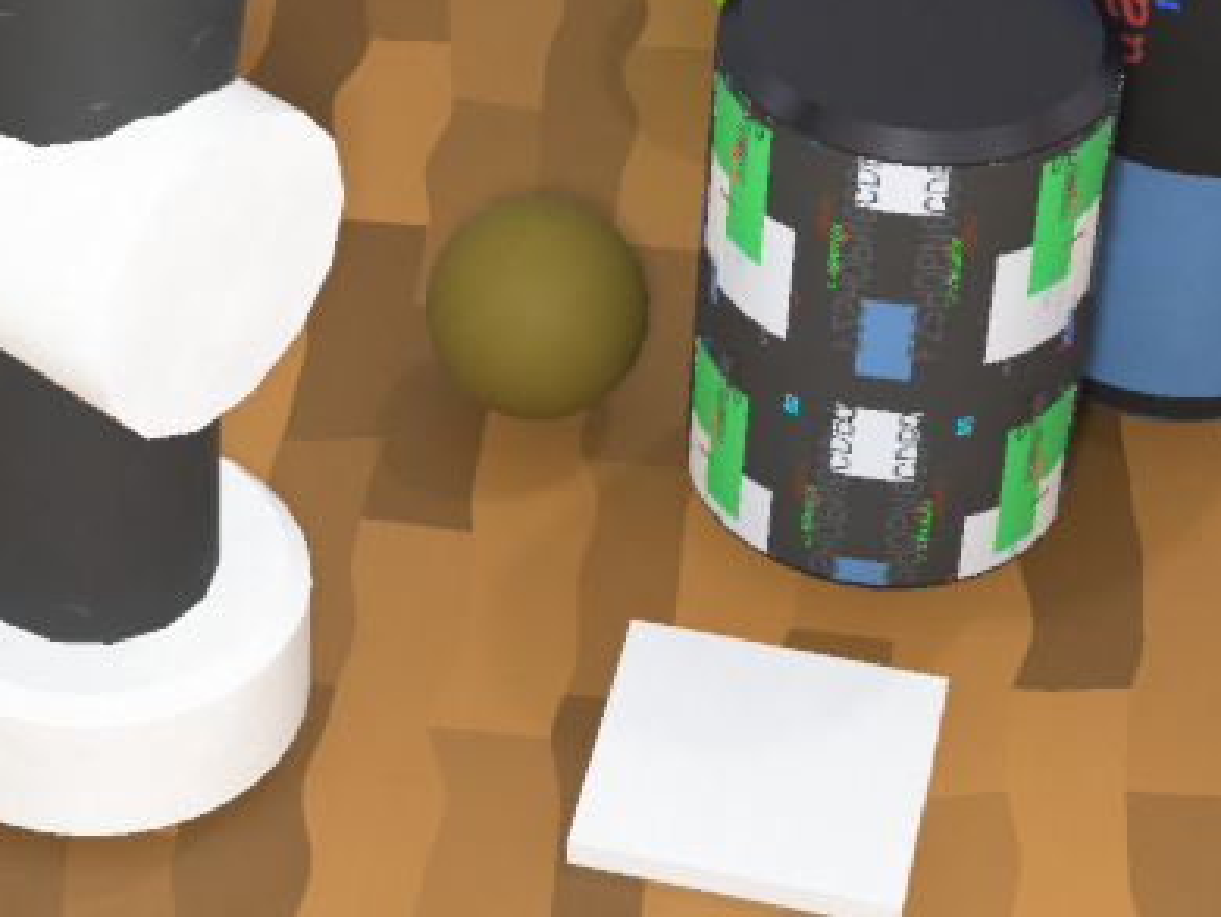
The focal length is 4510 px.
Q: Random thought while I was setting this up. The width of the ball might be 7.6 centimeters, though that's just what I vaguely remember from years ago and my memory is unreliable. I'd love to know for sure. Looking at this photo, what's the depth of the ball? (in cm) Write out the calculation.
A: Real size ≈ 4.3 cm
Edges: (427, 308), (646, 308)
Apparent size = 646 - 427 = 219 px
Distance = focal length · real size / apparent size = 4510 · 4.3 / 219 = 88.6 cm
